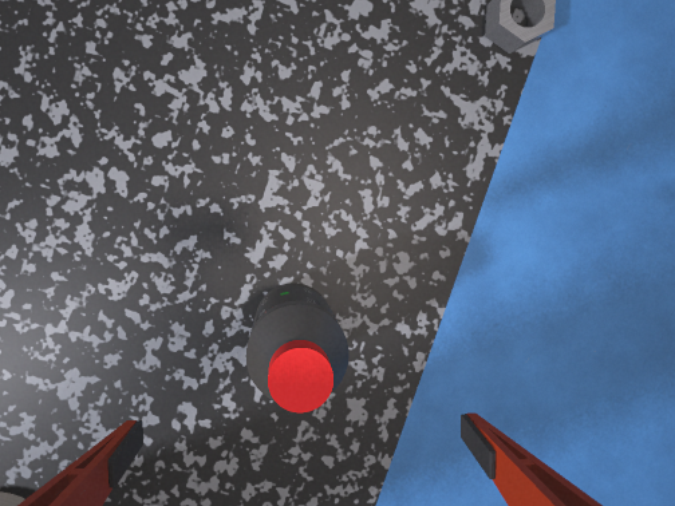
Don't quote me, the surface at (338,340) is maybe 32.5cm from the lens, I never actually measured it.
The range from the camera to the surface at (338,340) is 22.5cm.
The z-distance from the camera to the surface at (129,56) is 28cm.
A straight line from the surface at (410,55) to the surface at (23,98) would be 27.1cm long.
